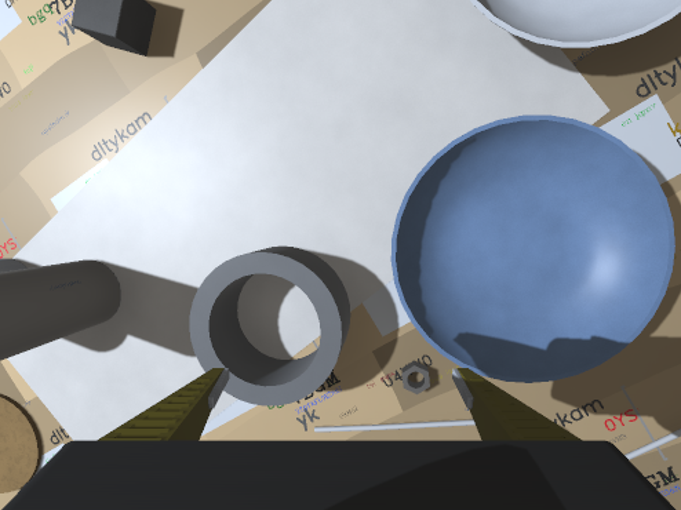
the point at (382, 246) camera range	29 cm
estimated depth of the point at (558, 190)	27 cm
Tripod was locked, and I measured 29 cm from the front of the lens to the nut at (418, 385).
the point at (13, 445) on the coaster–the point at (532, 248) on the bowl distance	46 cm
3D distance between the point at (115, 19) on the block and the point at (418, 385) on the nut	33 cm
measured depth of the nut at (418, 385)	29 cm
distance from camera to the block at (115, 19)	26 cm
